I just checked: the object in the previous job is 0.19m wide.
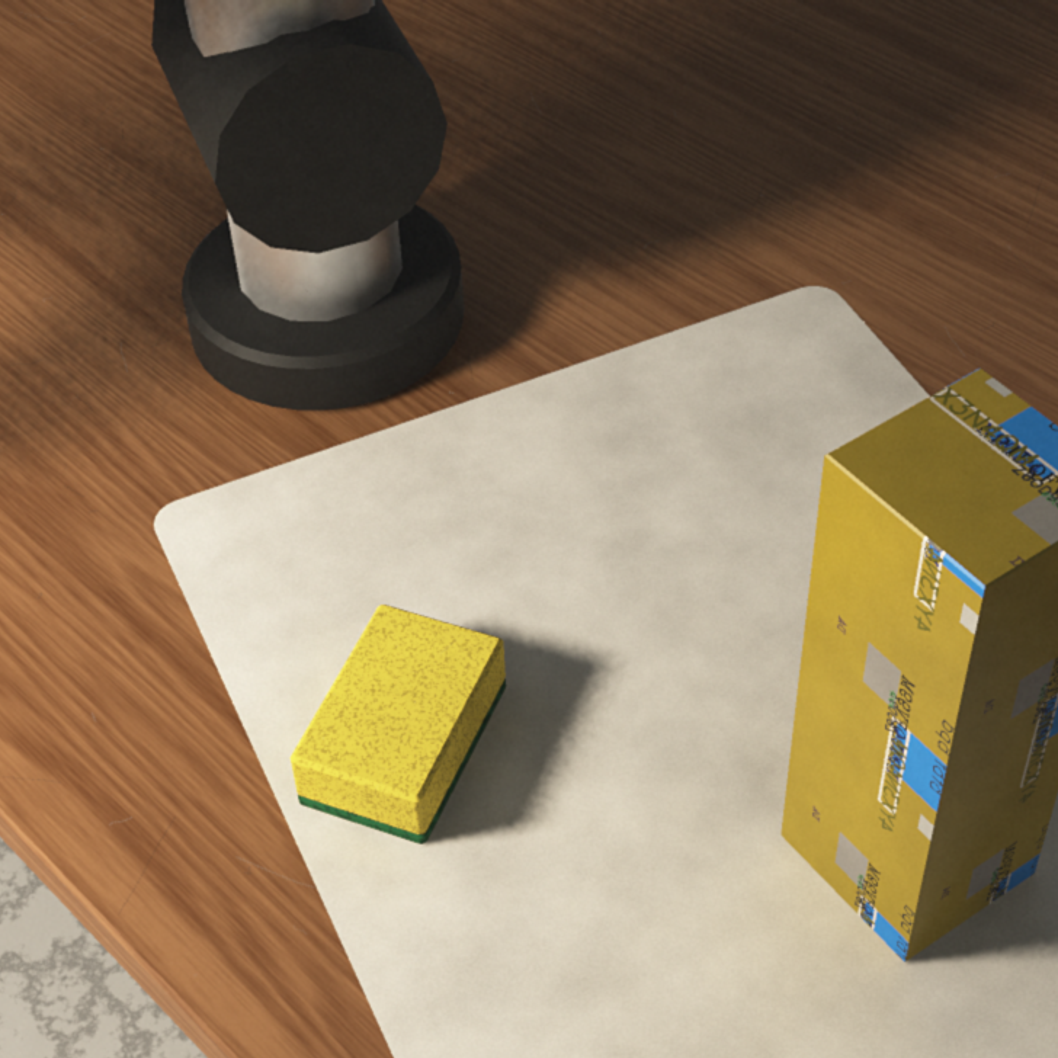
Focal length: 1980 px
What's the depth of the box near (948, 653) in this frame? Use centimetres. 61 centimetres, roughly.
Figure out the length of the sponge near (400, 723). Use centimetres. I'd put the sponge near (400, 723) at 9.1 centimetres.
